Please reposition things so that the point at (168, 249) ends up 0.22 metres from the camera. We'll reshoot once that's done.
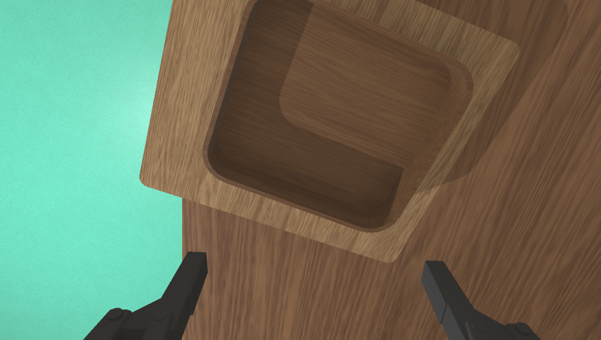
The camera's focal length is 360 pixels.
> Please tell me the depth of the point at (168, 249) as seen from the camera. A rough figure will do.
The camera is 1.46 metres from the point at (168, 249).
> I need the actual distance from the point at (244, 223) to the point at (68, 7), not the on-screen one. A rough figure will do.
Roughly 1.06 metres.
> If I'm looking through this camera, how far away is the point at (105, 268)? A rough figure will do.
Roughly 1.51 metres.
